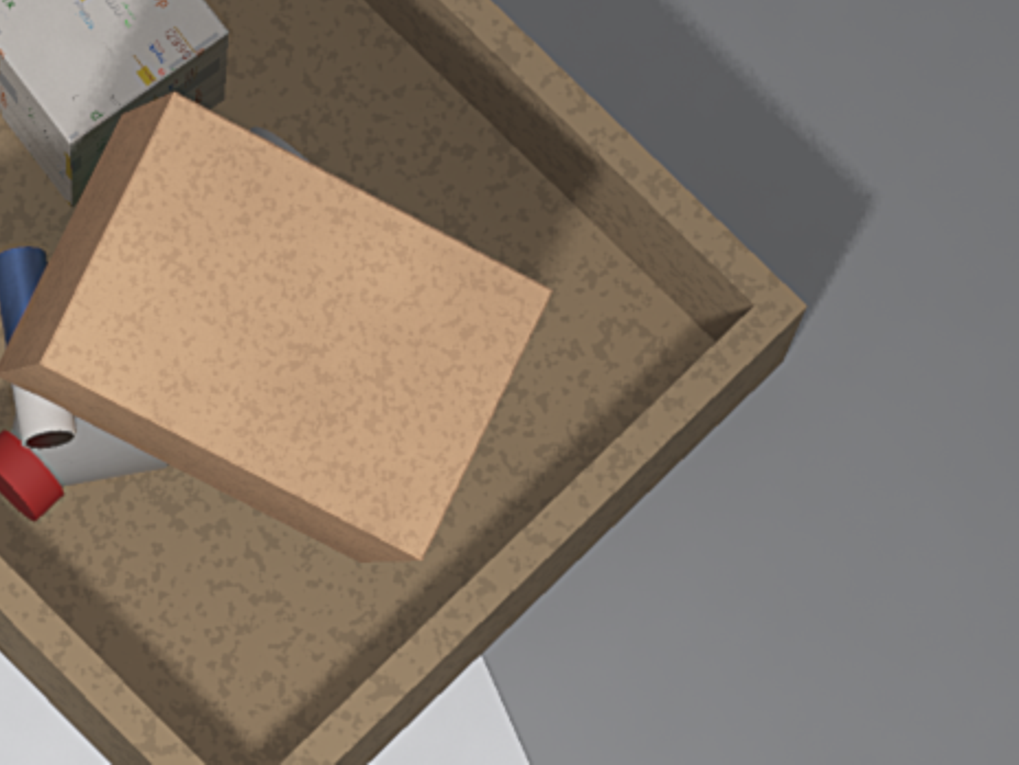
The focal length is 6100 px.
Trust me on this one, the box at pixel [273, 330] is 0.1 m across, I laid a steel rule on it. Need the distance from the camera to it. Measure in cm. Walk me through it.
Physical size = 10.0 cm (from the question)
Endpoints: (68, 225), (481, 437)
Size in pixels = √((481 − 68)² + (437 − 225)²) = 464 px
Depth = focal length × physical size ÷ size in pixels = 6100 × 10.0 ÷ 464 = 131.5 cm
